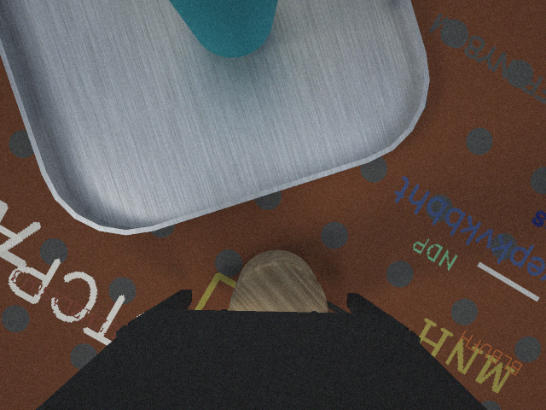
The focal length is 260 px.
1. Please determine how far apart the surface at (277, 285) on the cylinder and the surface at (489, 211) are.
Roughly 141 mm in a straight line.
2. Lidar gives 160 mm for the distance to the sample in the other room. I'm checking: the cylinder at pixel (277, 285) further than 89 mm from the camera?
yes
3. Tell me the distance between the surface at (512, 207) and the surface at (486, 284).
Approximately 51 mm.
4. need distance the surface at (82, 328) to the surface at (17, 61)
My estimate is 162 mm.
